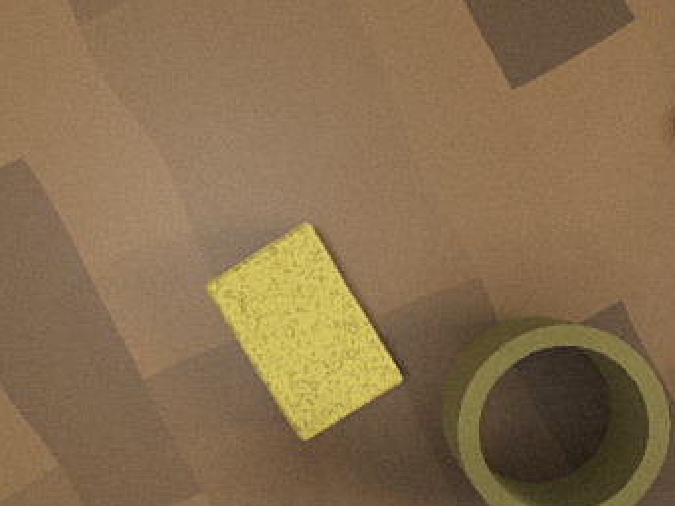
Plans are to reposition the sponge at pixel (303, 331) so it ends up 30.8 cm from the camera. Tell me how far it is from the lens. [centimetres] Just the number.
37.6
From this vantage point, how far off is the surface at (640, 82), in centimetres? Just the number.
41.4
